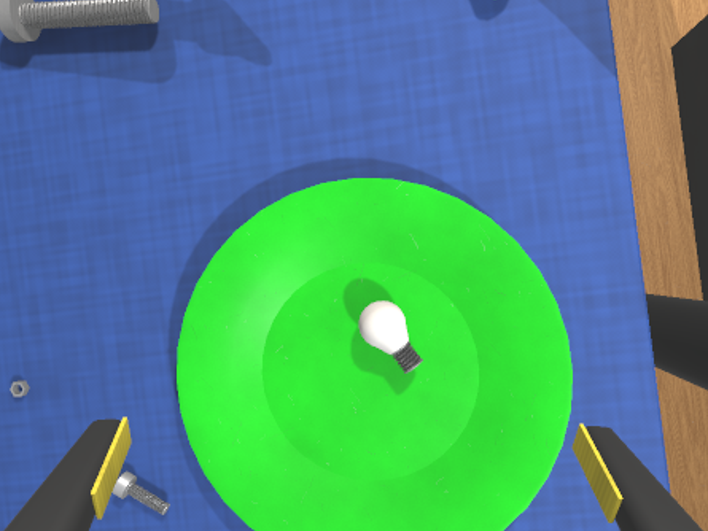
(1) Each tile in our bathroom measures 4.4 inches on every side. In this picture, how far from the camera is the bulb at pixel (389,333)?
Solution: Approximately 13.1 inches
